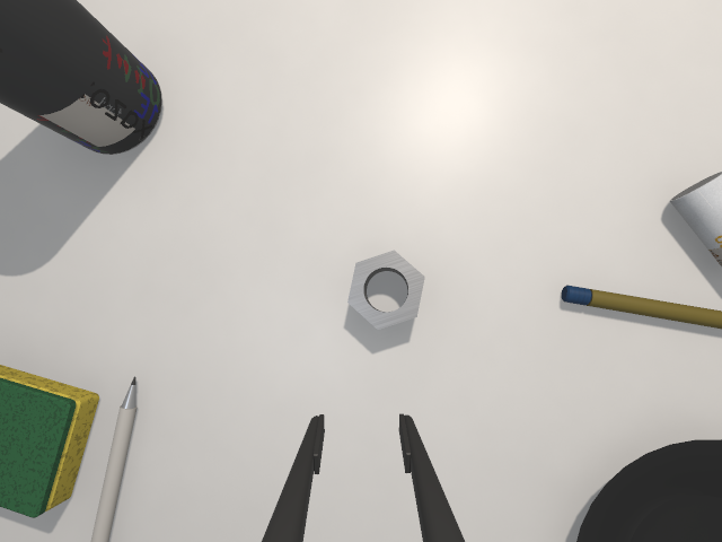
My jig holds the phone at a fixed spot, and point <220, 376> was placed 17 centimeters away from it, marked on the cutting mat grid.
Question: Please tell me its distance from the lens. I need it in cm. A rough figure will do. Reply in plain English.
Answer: The distance from the camera to point <220, 376> is 17 centimeters.

